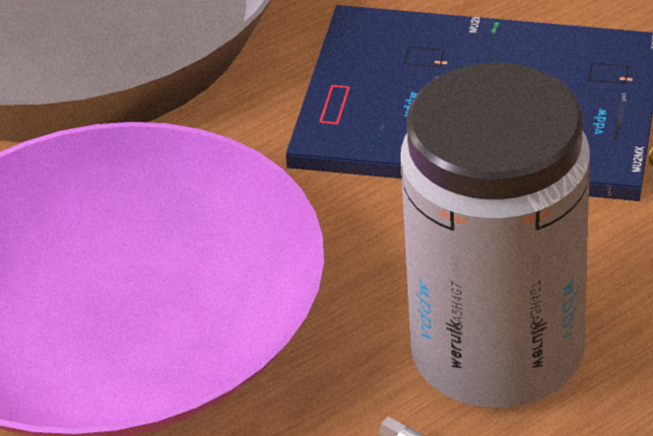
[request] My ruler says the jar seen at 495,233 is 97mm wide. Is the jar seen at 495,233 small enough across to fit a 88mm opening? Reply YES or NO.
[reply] NO
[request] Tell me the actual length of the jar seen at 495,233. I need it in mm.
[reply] 193
